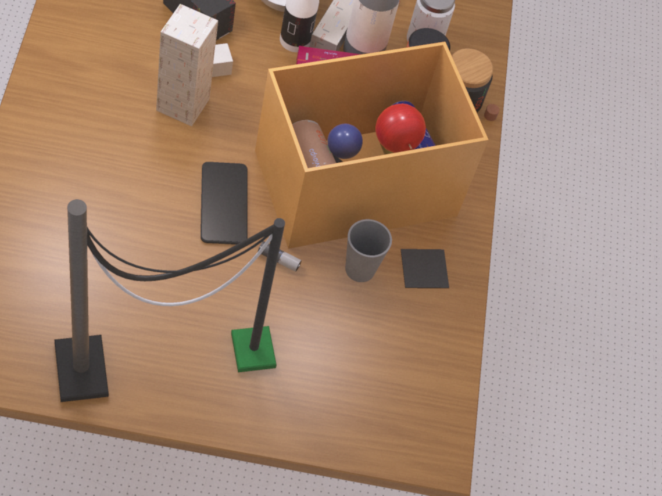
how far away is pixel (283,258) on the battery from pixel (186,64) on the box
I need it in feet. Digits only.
1.1

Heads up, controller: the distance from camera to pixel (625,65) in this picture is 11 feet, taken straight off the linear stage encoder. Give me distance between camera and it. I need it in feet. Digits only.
11

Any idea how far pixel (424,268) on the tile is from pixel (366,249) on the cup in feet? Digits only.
0.3

